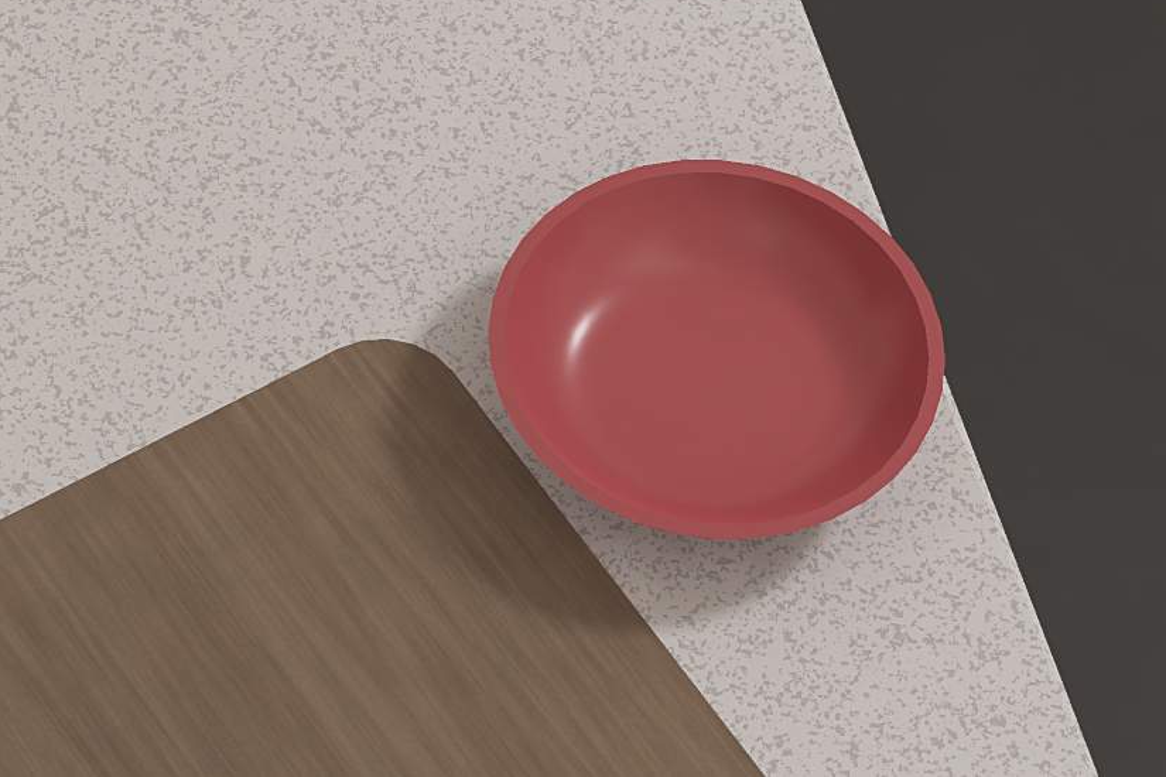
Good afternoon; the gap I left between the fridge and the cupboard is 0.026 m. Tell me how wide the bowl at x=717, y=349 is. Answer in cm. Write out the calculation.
Depth ~ 93.8 cm
Endpoints: (489, 319), (942, 379)
Span in the image = sqrt((942 - 489)**2 + (379 - 319)**2) = 457 px
Focal length ~ 5100 px
True span = depth * span in the image / focal length = 93.8 * 457 / 5100 = 8.4 cm
